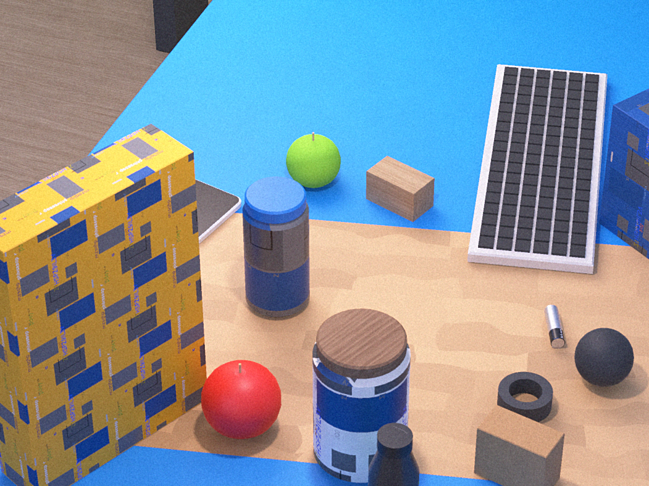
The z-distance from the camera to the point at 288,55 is 7 ft.
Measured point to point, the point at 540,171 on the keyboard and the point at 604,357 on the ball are 1 ft apart.
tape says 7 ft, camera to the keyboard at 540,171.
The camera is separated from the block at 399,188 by 7 ft.
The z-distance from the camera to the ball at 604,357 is 6 ft.
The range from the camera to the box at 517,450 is 6 ft.
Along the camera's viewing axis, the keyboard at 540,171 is 7 ft out.
